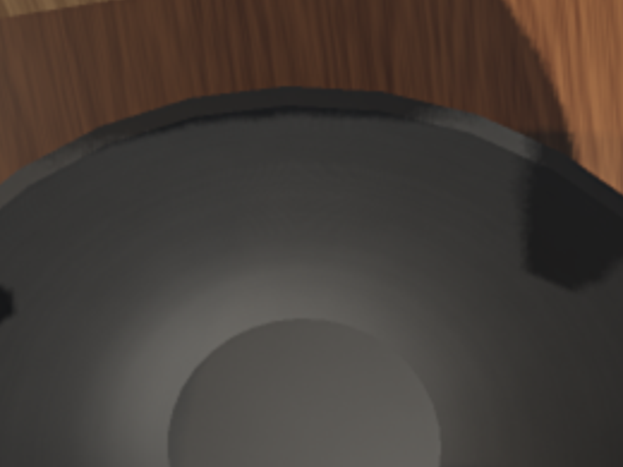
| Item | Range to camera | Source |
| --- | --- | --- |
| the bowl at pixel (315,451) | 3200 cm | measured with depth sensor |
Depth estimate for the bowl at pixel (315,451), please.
It looks closer to 19 cm, so I'd double-check that 3200 cm.
